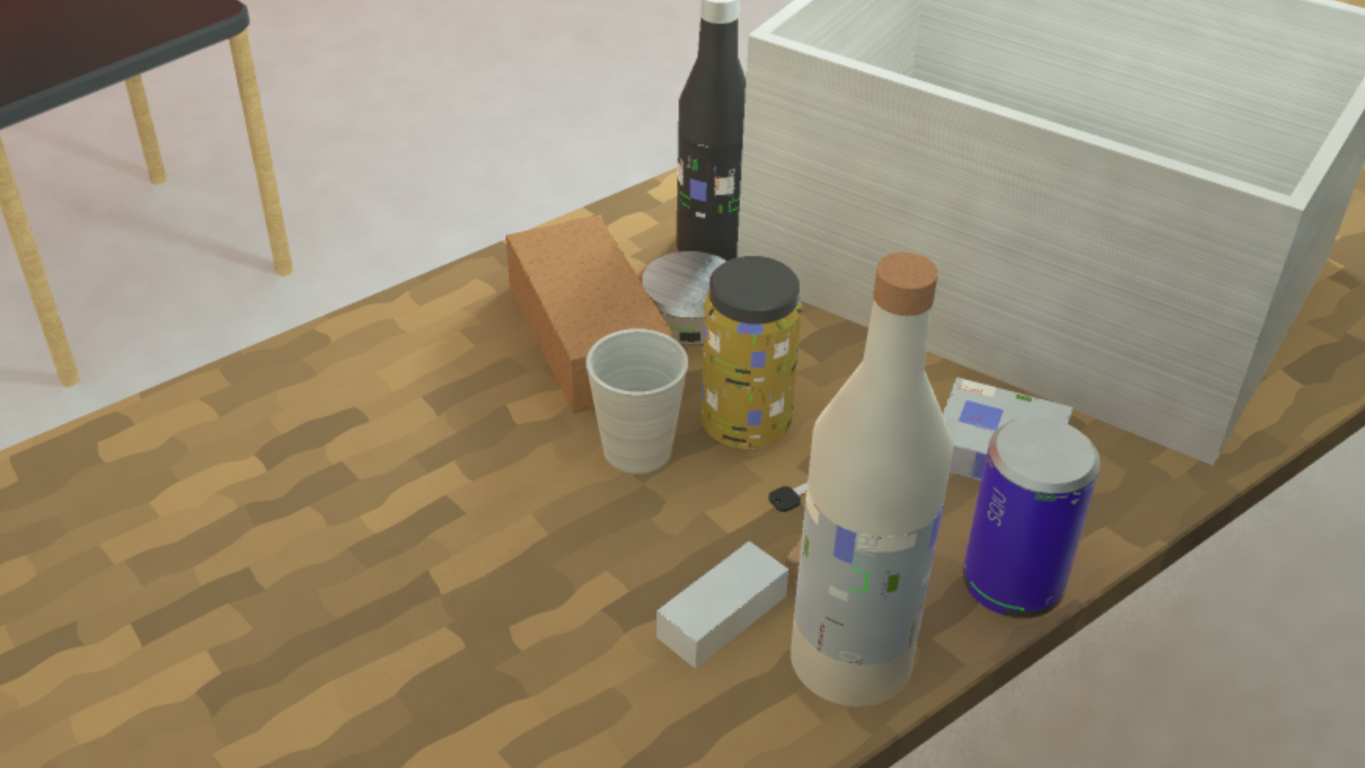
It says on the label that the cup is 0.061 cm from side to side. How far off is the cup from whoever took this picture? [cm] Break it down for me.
0.061 cm can't be right, so I'll go by the picture.
Physical span ≈ 6.1 cm
Endpoints: (593, 392), (680, 408)
Span in pixels = √((680 − 593)² + (408 − 392)²) = 88 px
Focal length ≈ 1470 px
Distance from the camera = focal length × physical span ÷ span in pixels = 1470 × 6.1 ÷ 88 = 101.9 cm
